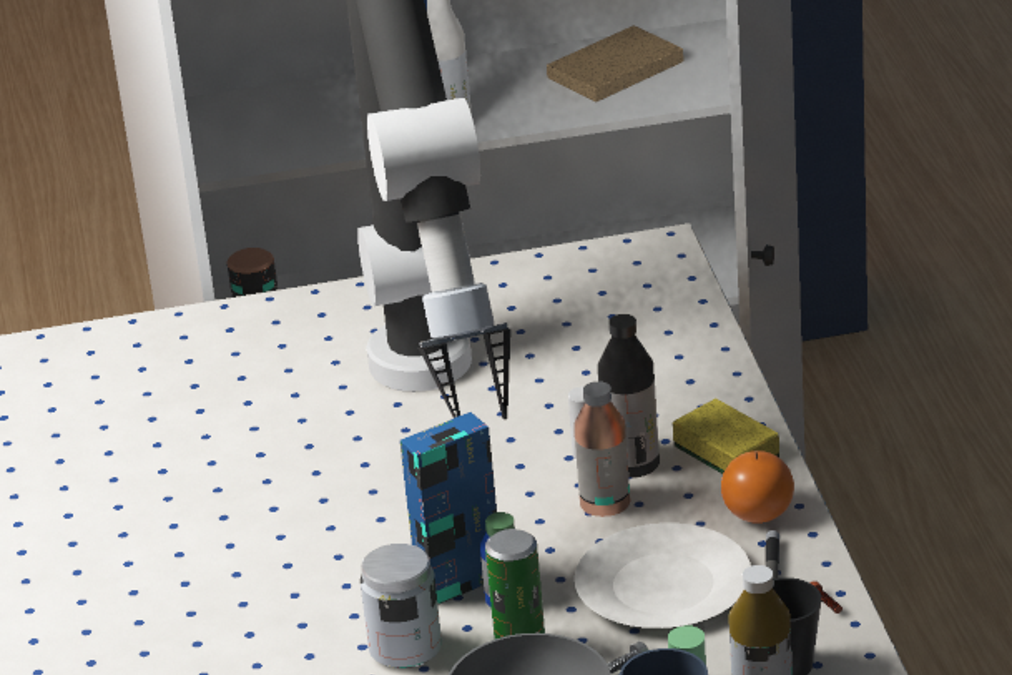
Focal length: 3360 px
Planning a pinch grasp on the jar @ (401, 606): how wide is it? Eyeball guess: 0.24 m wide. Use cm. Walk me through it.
Distance from the camera: about 345.0 cm
Opposite edges: (365, 609), (436, 601)
Size in pixels = sqrt((436 - 365)^2 + (609 - 601)^2) = 71 px
Real size = distance from the camera * size in pixels / focal length = 345.0 * 71 / 3360 = 7.3 cm
